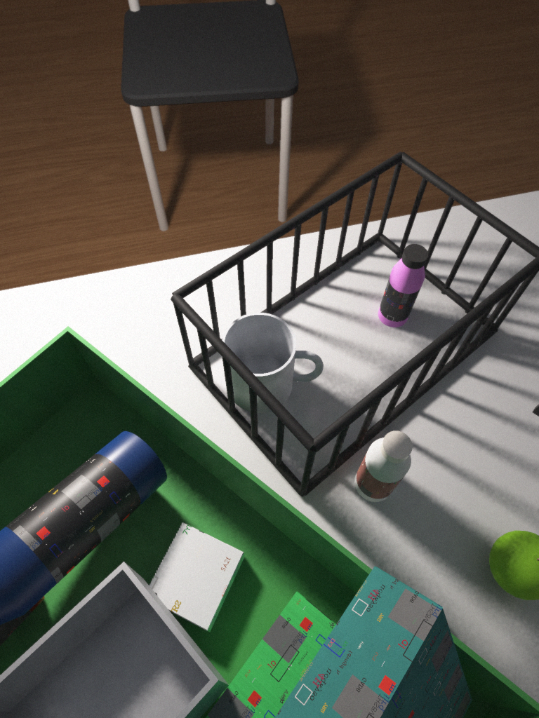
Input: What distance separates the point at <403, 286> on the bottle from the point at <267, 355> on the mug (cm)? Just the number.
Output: 20.4
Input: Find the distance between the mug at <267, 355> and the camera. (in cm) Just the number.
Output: 72.4
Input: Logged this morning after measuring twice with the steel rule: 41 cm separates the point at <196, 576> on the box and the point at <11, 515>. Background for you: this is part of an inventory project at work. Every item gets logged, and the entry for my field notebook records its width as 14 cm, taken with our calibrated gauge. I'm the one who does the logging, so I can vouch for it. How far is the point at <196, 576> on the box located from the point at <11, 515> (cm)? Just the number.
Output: 41
